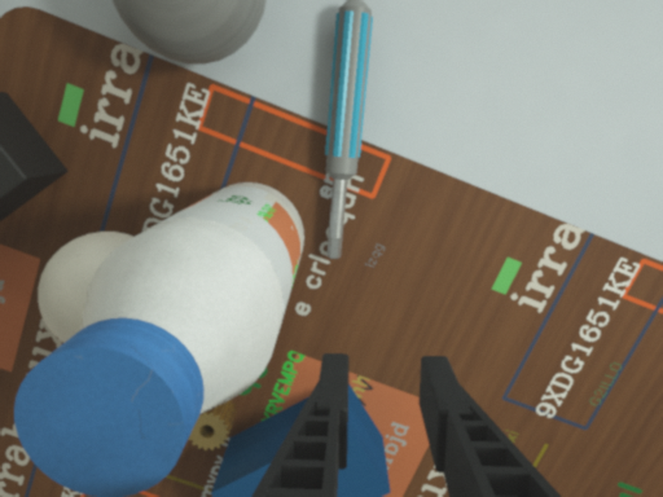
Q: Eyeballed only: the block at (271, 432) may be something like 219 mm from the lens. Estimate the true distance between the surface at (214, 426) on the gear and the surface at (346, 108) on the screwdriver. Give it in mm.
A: approx. 160 mm
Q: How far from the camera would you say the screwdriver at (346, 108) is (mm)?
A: approx. 204 mm
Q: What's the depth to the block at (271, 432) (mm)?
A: approx. 240 mm
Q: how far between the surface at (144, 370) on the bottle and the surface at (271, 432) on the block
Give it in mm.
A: approx. 171 mm
